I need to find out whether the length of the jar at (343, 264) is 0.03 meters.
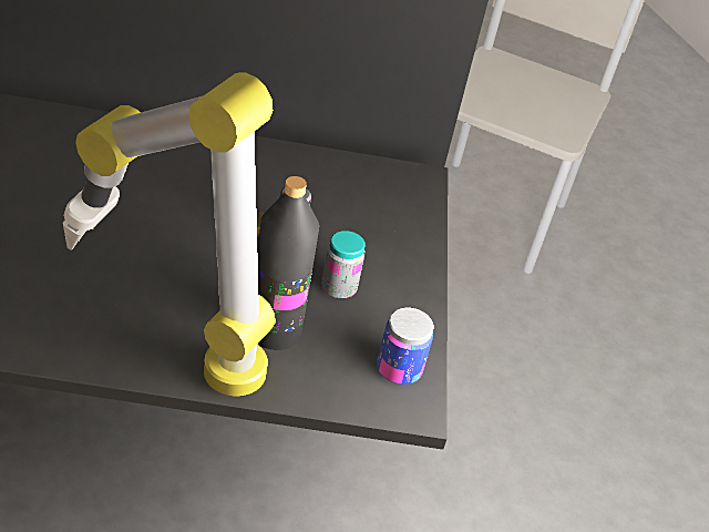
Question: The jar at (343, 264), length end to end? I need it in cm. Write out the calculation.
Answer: Distance ≈ 172.8 cm
Opposite edges: (336, 297), (349, 232)
Size in the image = √((349 - 336)² + (297 - 232)²) = 66 px
Focal length ≈ 1020 px
Actual size = distance · size in the image / focal length = 172.8 · 66 / 1020 = 11.2 cm
